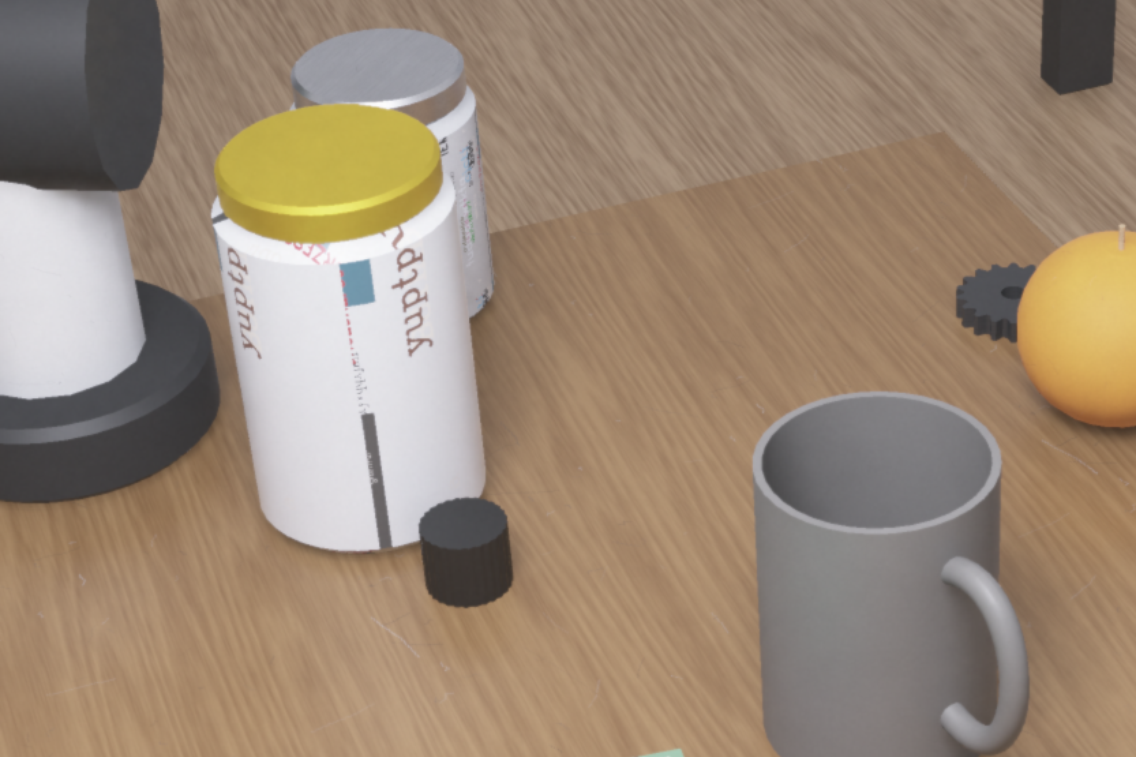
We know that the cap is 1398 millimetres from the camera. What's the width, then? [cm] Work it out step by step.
Distance = 139.8 cm (from the question)
Edges: (423, 557), (508, 547)
Size in the image = sqrt((508 - 423)^2 + (557 - 547)^2) = 86 px
Focal length: about 2830 px
Physical size = distance * size in the image / focal length = 139.8 * 86 / 2830 = 4.2 cm
